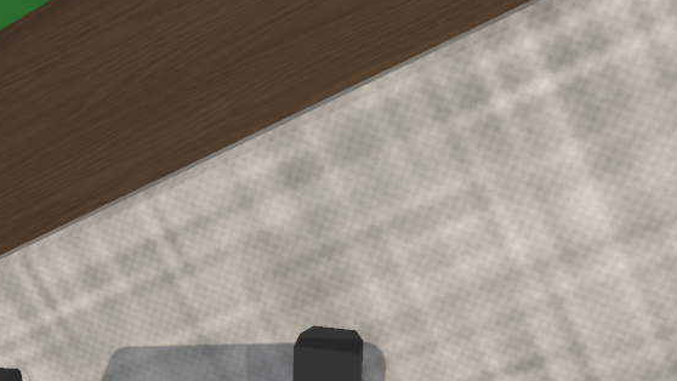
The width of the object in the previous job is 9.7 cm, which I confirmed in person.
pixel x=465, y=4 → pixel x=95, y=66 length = 53 cm
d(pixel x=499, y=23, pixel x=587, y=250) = 5 cm
